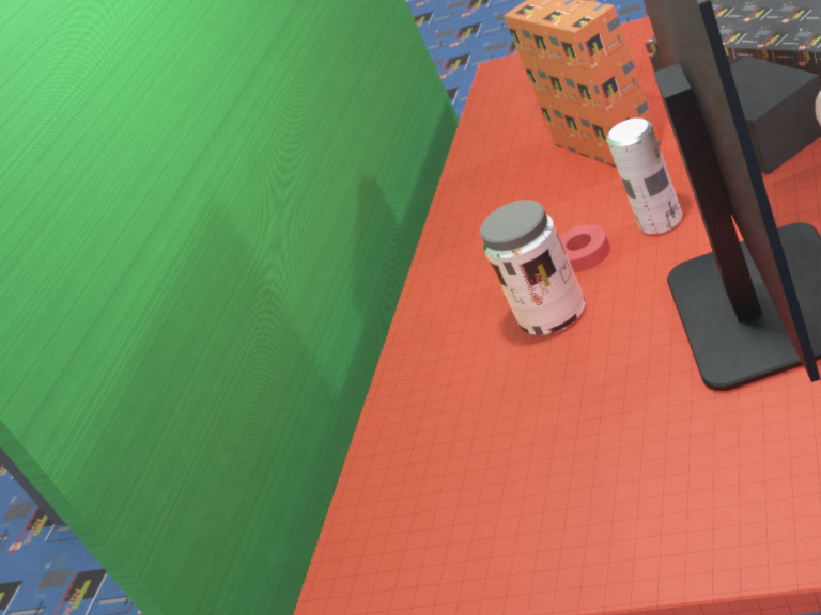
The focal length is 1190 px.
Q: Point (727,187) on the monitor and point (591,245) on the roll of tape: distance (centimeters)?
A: 34 cm
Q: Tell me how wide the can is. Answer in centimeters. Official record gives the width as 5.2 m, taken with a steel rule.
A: That 5.2 m doesn't fit this picture. I'd estimate 5.2 cm.
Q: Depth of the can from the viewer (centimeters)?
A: 135.1 cm
